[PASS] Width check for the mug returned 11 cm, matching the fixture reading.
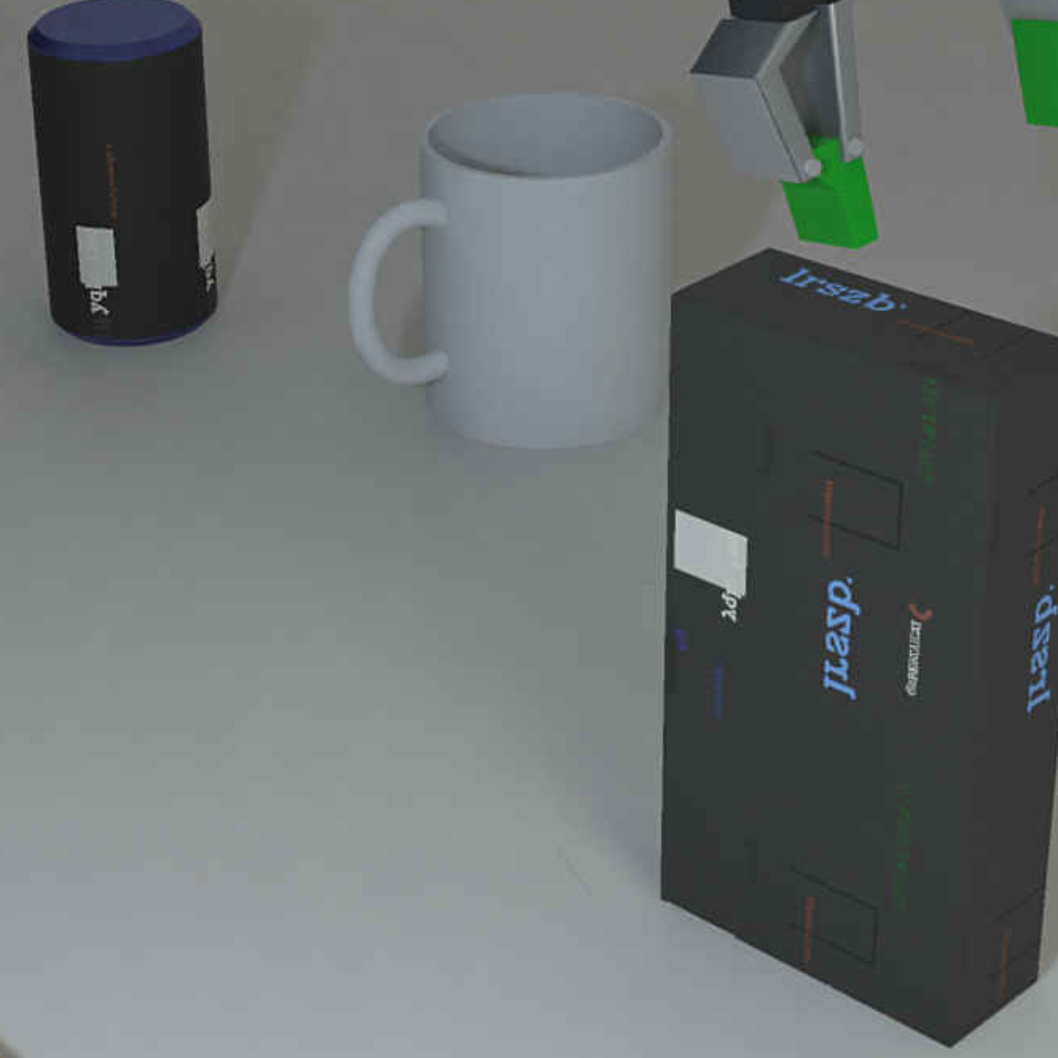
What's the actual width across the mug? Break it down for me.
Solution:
True span ≈ 11.0 cm (your figure)
Answer: 11.0 cm
